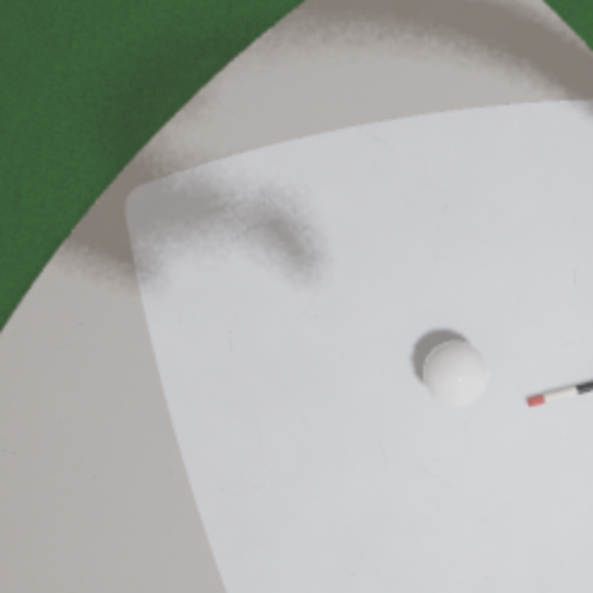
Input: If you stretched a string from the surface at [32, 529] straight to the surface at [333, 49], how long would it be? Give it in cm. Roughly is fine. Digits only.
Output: 50
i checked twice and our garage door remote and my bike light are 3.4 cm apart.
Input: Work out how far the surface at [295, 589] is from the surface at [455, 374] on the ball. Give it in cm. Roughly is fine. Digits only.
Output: 24
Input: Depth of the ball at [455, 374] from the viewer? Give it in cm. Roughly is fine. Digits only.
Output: 34
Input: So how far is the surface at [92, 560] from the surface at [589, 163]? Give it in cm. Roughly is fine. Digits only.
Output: 55
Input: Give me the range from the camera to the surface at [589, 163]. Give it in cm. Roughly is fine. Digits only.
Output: 37
